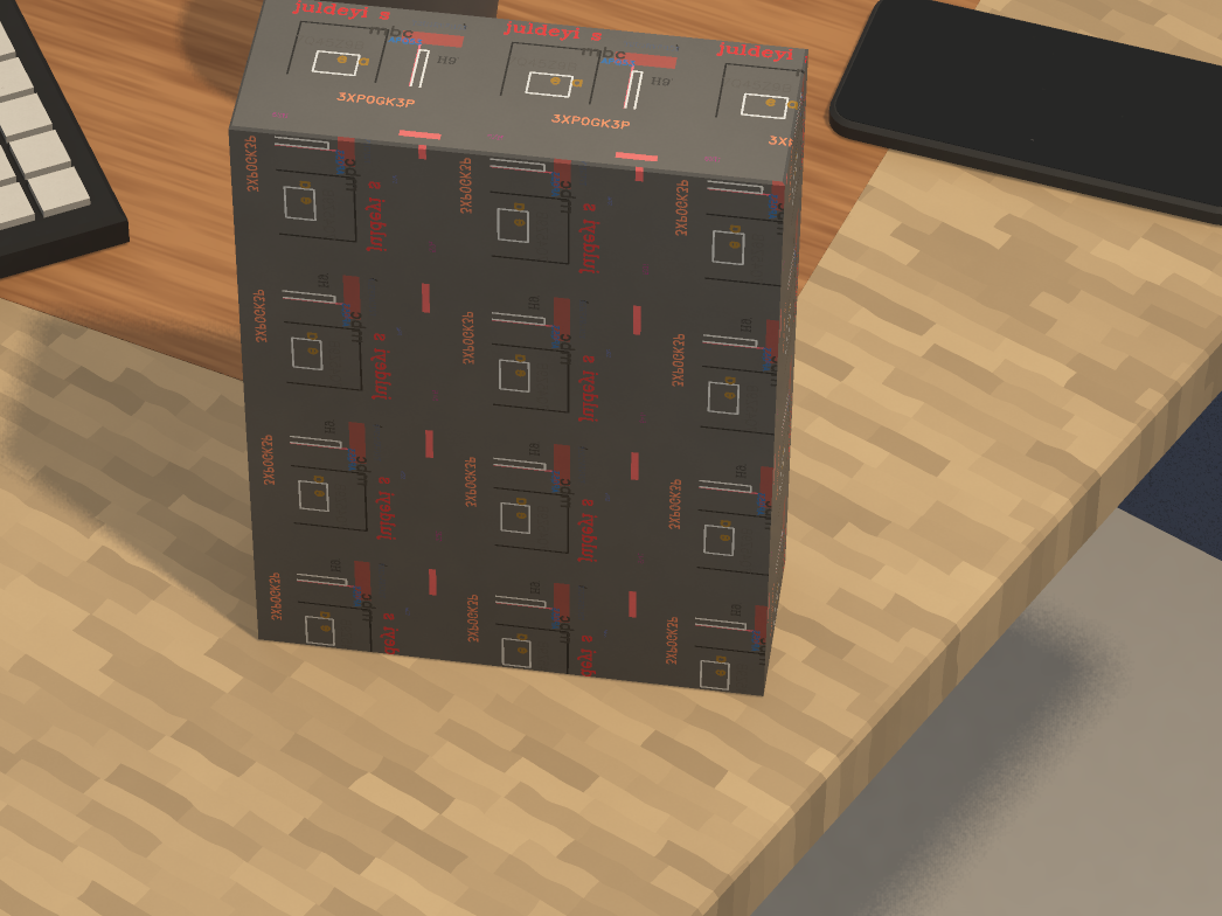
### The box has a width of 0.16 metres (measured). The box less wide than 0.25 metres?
yes

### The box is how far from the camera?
1.56 metres

